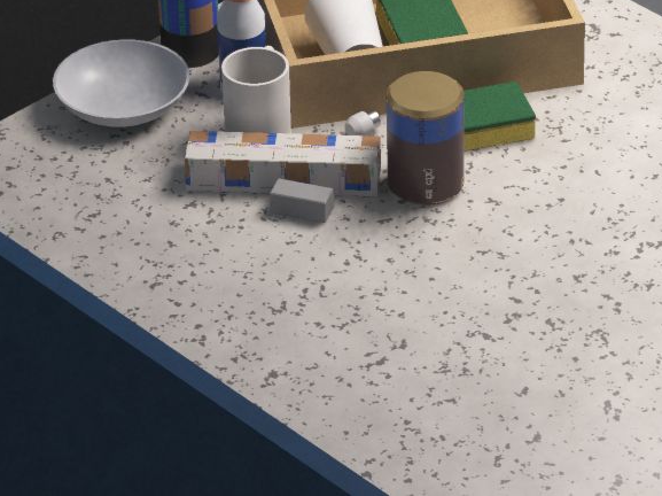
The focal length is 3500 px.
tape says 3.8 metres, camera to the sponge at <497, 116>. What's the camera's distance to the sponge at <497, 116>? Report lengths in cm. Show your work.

Depth = 380.0 cm (as stated)
There's nothing to calculate: the depth is 380.0 cm.
